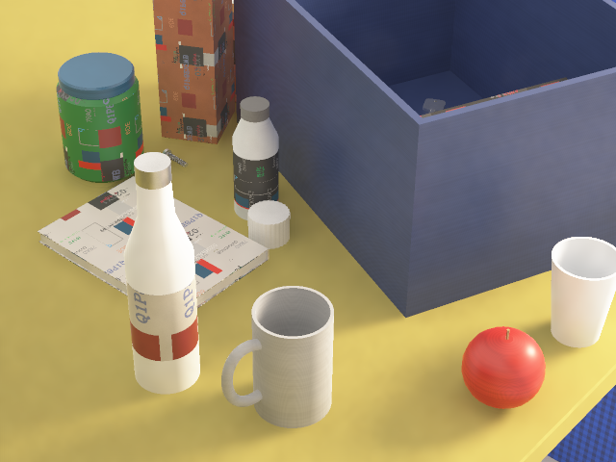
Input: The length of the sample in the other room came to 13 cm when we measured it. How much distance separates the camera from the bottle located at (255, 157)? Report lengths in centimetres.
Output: roughly 134.6 centimetres
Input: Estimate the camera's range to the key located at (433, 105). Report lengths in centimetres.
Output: roughly 157.9 centimetres
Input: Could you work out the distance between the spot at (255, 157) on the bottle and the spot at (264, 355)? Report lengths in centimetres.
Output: roughly 29.9 centimetres
